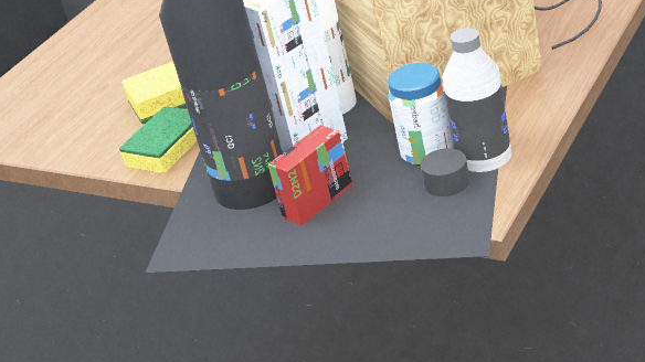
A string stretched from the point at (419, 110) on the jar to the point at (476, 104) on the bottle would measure 0.07 meters.
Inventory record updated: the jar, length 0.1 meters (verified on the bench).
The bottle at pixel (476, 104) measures 0.06 meters across.
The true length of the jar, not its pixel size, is 0.1 meters.
